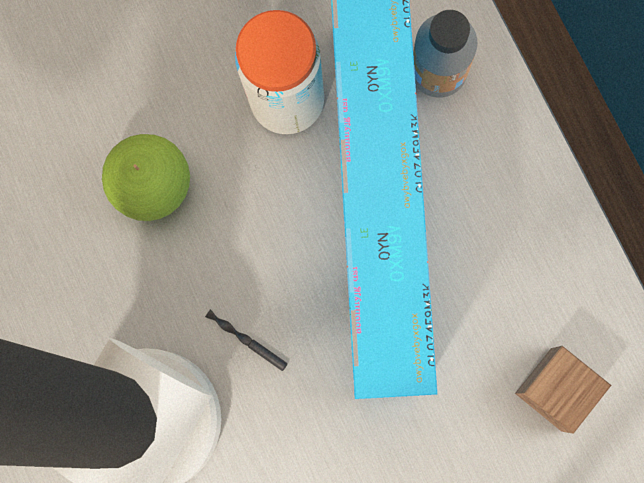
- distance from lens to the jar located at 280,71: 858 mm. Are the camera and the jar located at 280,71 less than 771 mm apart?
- No.
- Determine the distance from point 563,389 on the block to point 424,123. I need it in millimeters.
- 291 mm.
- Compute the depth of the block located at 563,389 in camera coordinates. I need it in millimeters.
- 910 mm.
